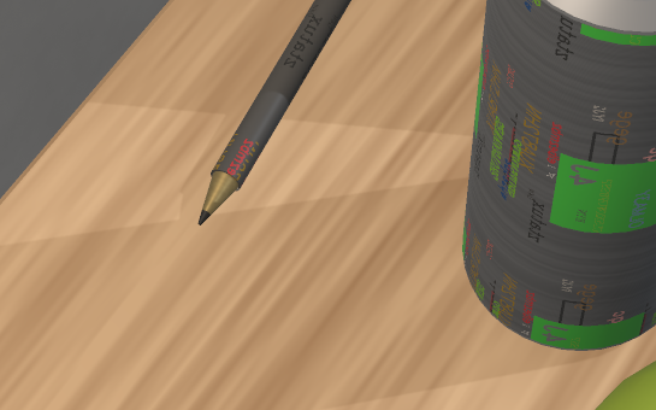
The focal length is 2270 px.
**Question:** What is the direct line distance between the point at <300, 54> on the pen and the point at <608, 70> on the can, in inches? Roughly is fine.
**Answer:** 6 inches

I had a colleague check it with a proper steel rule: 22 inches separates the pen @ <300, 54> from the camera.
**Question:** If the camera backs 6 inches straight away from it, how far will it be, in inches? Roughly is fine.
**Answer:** 28 inches

